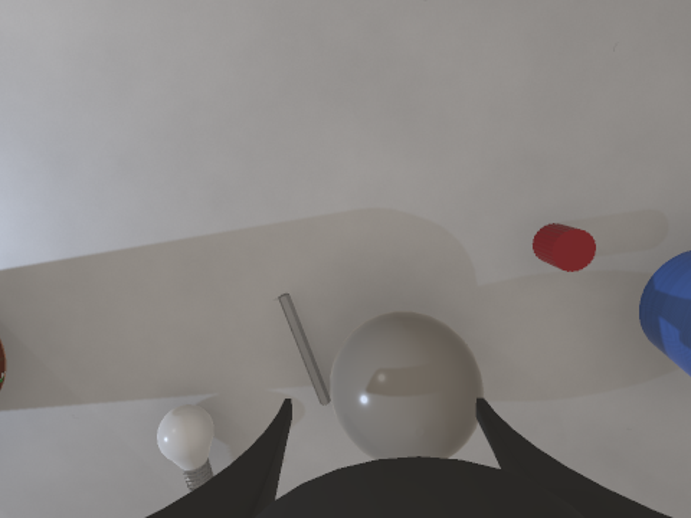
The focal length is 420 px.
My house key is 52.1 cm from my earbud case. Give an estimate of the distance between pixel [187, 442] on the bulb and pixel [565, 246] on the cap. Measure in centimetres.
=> 19.8 cm
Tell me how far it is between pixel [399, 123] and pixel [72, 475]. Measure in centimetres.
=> 26 cm
